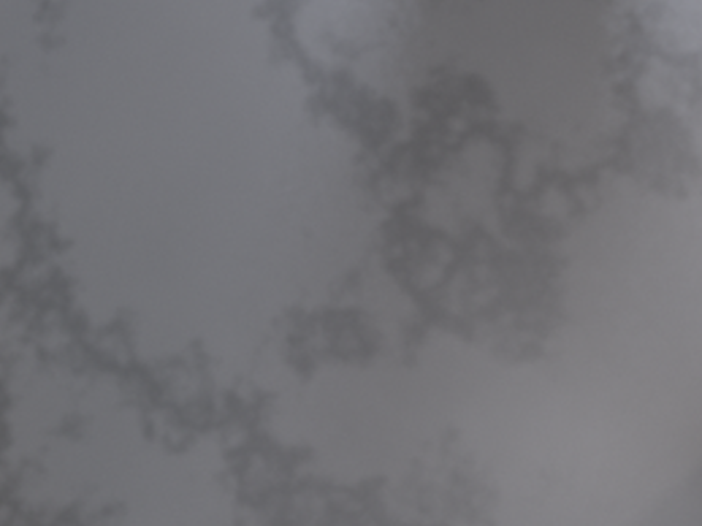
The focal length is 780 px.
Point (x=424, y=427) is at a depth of 31.3 cm.
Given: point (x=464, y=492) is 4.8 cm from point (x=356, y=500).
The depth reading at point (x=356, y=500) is 33.6 cm.
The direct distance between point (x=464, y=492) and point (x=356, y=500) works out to 4.8 cm.
